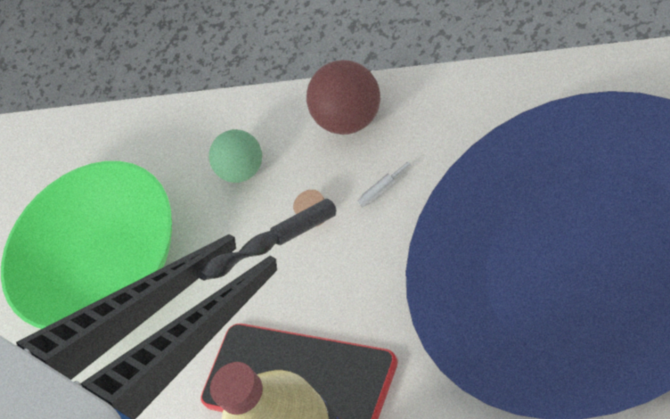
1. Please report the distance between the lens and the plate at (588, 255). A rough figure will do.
1.15 metres
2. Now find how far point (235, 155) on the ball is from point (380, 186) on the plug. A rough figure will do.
0.12 metres
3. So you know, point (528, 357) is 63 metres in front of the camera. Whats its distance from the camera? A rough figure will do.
About 1.13 metres, going by the photo. Is 63 metres a typo?
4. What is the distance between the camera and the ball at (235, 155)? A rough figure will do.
1.28 metres
